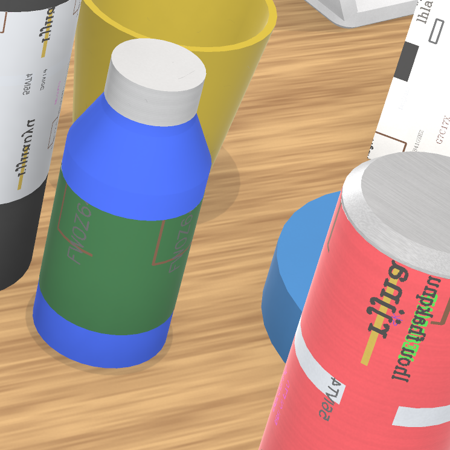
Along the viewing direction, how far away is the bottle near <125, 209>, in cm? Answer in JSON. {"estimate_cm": 53.6}
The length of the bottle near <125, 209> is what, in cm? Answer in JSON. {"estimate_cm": 11.3}
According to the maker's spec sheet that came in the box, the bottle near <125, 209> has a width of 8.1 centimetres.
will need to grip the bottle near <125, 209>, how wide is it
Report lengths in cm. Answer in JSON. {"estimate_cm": 8.1}
